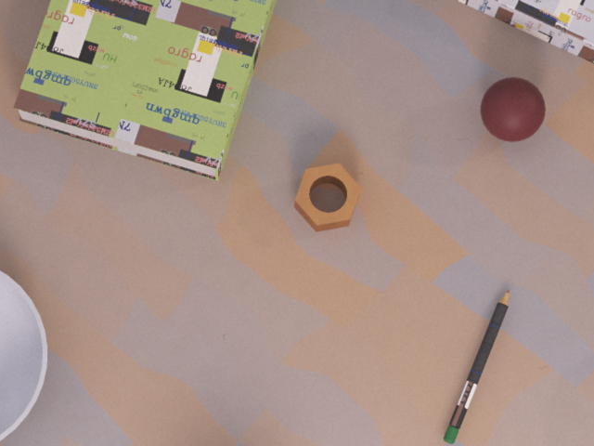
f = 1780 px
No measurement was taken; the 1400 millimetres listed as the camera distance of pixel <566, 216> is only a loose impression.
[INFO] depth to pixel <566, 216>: 1189 millimetres.
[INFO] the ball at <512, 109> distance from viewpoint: 1161 millimetres.
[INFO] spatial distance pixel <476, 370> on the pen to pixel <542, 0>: 250 millimetres.
